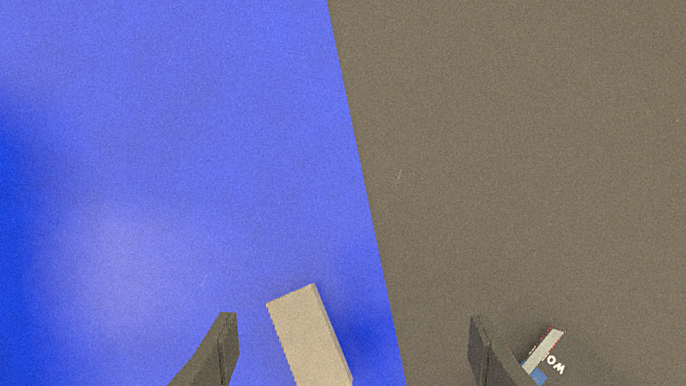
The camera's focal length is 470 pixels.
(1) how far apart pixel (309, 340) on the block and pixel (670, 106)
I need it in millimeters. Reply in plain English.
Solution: Taking depth into account, pixel (309, 340) on the block and pixel (670, 106) are 294 millimetres apart.
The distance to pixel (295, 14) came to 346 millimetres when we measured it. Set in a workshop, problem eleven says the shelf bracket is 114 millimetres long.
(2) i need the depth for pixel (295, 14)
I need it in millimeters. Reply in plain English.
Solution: Seen from the camera, pixel (295, 14) lies at a depth of 346 millimetres.
